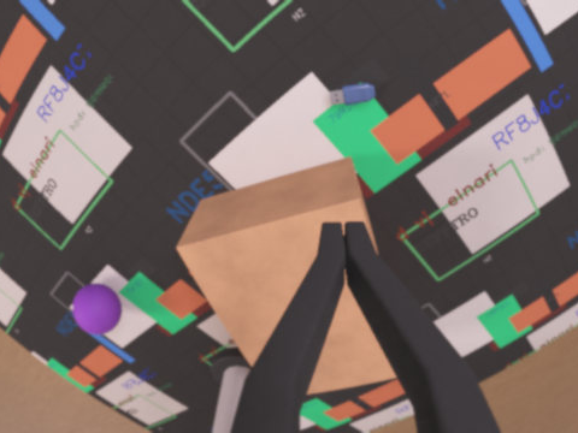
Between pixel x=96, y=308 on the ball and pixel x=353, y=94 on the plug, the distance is 37.6 centimeters.
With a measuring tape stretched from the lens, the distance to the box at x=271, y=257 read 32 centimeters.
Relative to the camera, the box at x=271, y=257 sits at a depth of 32 centimeters.
